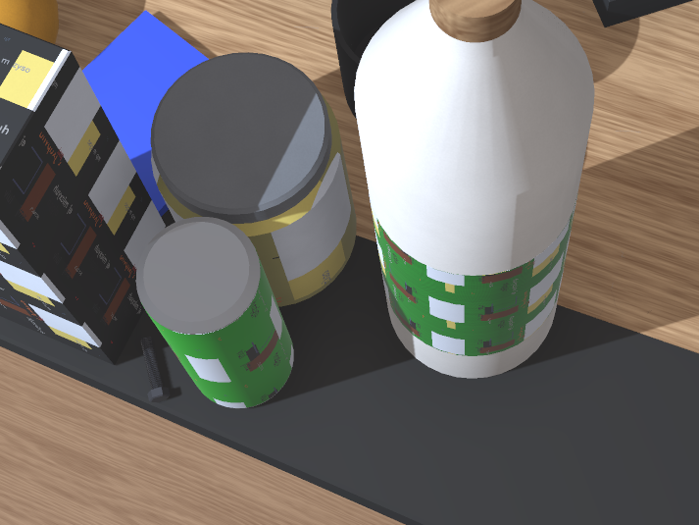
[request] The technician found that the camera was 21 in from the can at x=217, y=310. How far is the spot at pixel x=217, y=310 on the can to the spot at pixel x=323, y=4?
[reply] 9 in
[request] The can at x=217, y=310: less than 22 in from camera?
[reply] yep
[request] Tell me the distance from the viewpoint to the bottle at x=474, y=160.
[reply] 17 in
